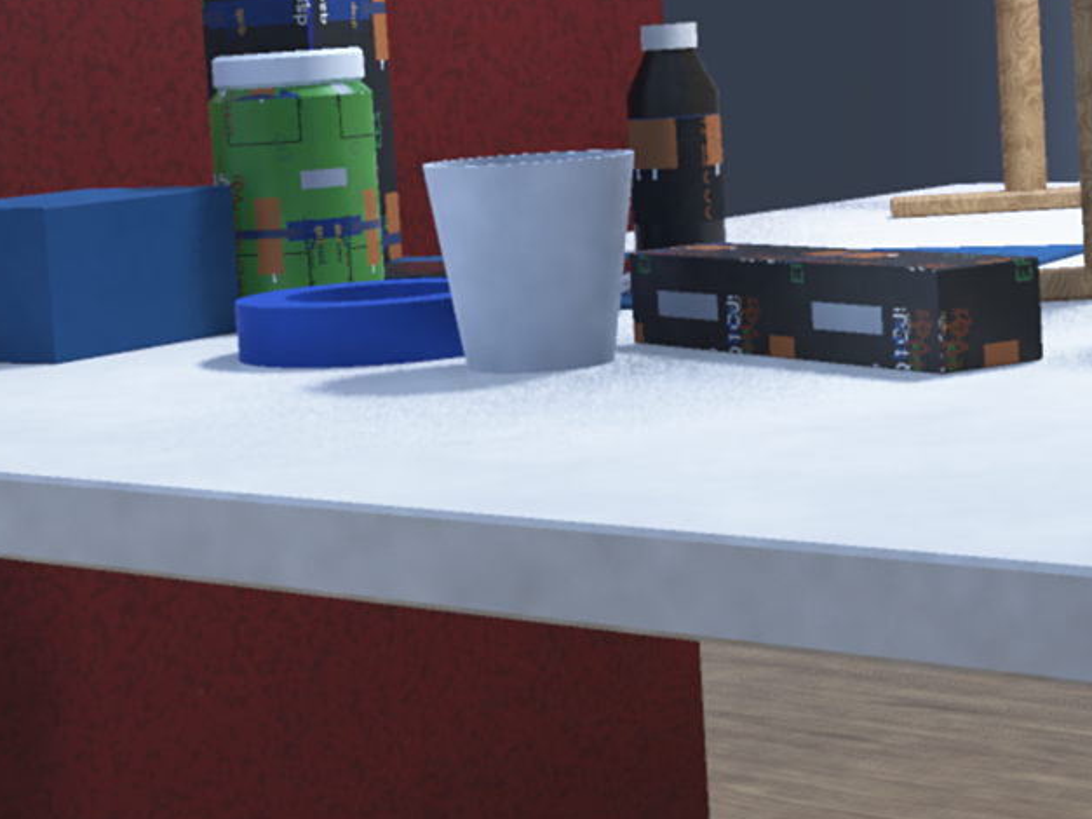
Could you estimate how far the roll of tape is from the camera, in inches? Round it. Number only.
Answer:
45
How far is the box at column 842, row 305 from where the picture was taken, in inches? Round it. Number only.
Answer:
41
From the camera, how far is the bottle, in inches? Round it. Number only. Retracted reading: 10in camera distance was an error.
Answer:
62
